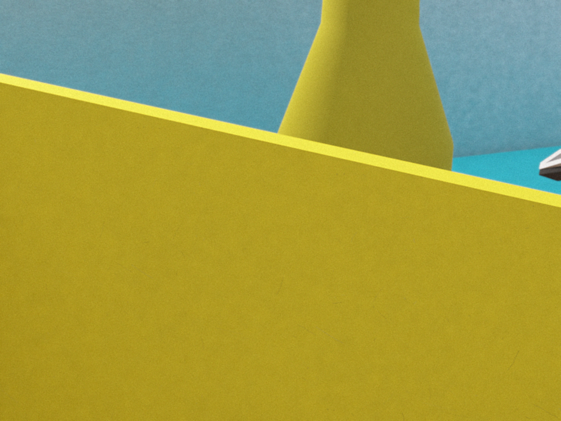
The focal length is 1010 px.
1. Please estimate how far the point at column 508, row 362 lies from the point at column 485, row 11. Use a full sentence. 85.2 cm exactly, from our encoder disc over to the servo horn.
The point at column 508, row 362 and the point at column 485, row 11 are 279.1 cm apart.
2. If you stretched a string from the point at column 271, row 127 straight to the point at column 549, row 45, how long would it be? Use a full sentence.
Going straight from the point at column 271, row 127 to the point at column 549, row 45 covers 90.6 cm.
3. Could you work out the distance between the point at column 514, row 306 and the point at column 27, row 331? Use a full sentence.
A straight line from the point at column 514, row 306 to the point at column 27, row 331 would be 15.7 cm long.
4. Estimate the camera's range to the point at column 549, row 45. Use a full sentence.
The point at column 549, row 45 sits 300.1 cm from the camera.
